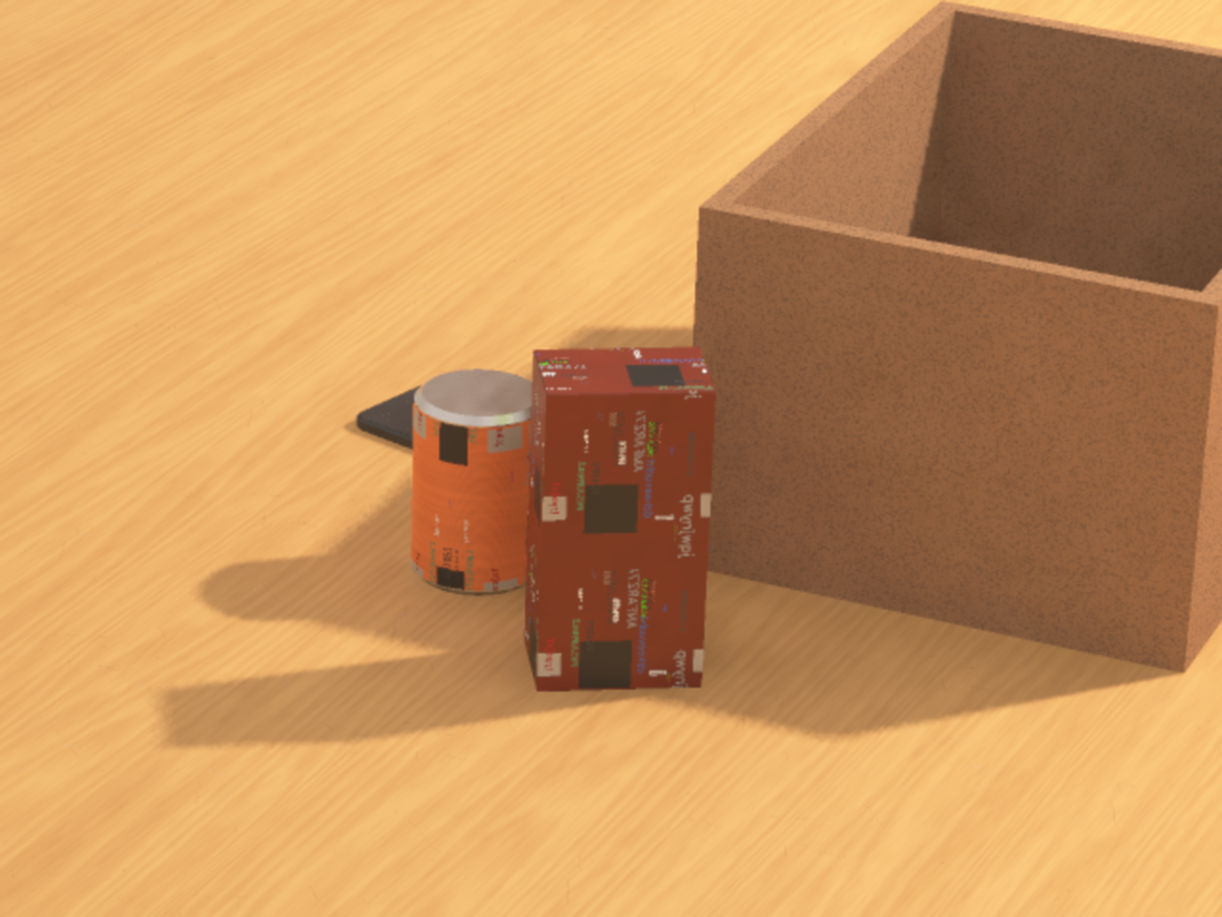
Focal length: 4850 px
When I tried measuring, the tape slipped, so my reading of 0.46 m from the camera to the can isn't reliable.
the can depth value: 2.69 m
